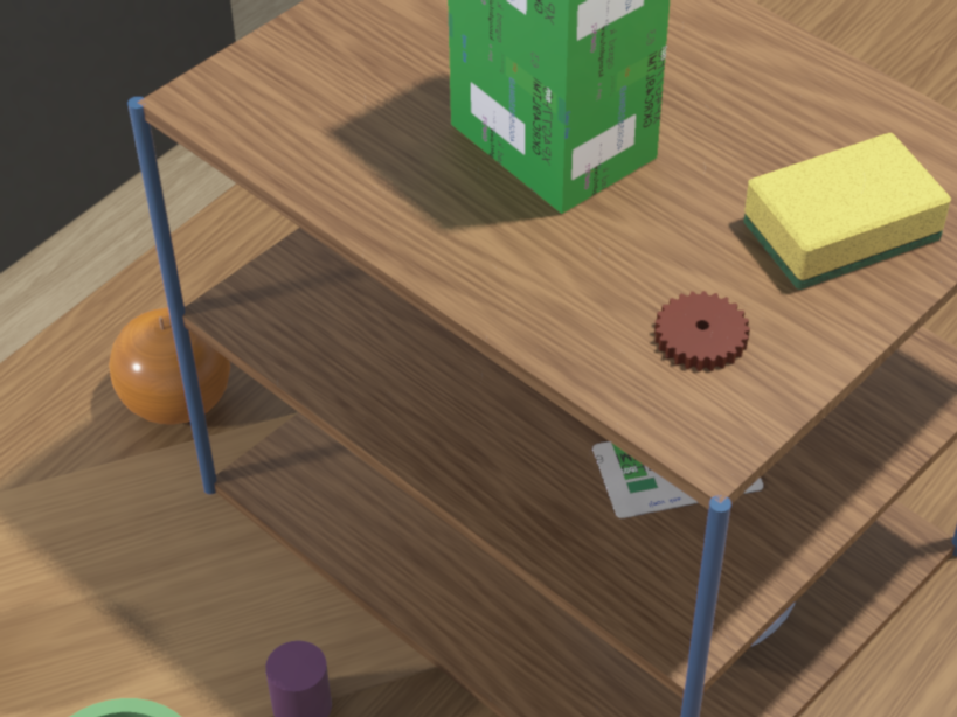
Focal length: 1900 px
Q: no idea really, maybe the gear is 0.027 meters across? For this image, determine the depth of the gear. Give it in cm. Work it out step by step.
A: True size ~ 4.6 cm
Opposite edges: (654, 331), (749, 331)
Apparent size = 749 - 654 = 95 px
Depth = focal length * true size / apparent size = 1900 * 4.6 / 95 = 92.0 cm
